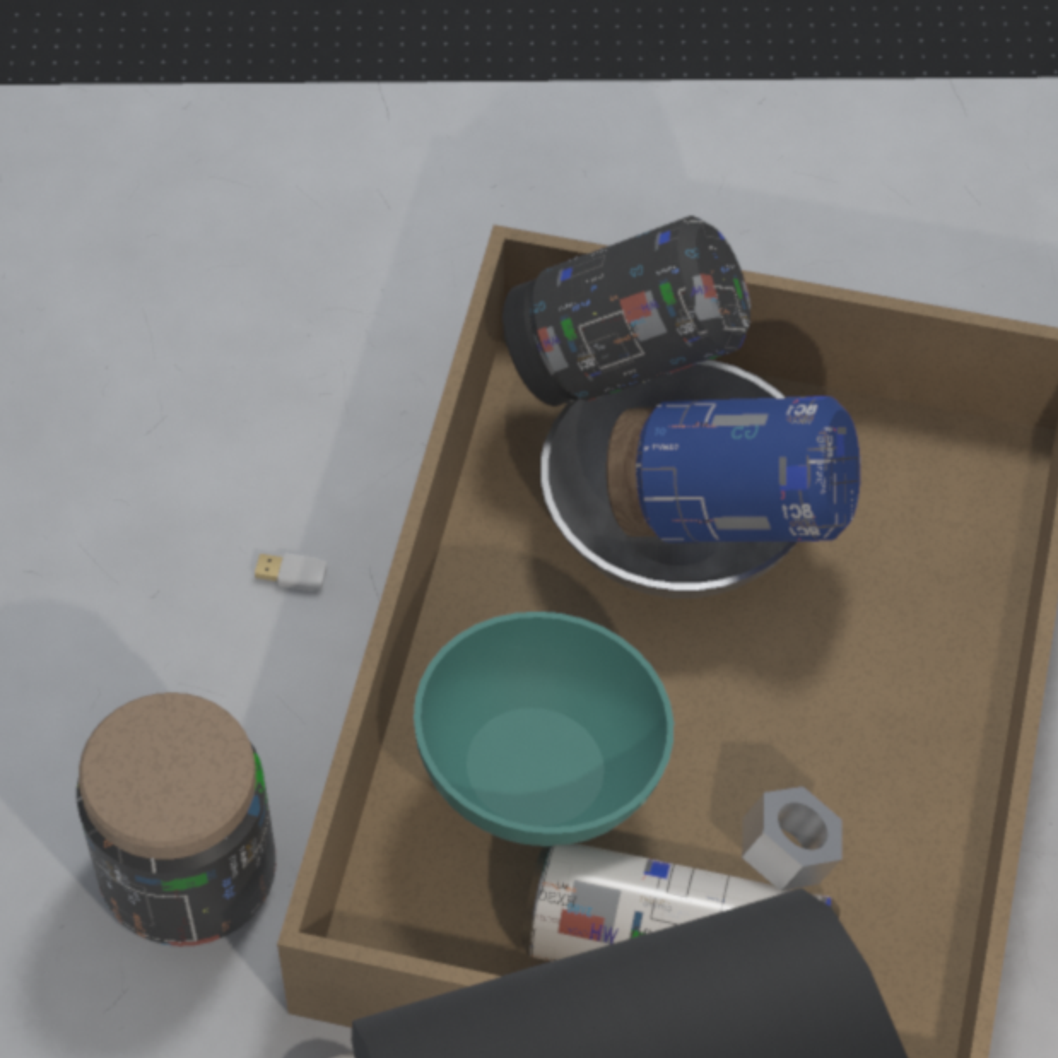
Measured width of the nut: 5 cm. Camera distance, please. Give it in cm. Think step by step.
True span ~ 5.0 cm (your figure)
Edge pixels: (754, 806), (829, 871)
Span in the image = sqrt((829 - 754)**2 + (871 - 806)**2) = 99 px
Focal length ~ 2760 px
Depth = focal length * true span / span in the image = 2760 * 5.0 / 99 = 139.4 cm
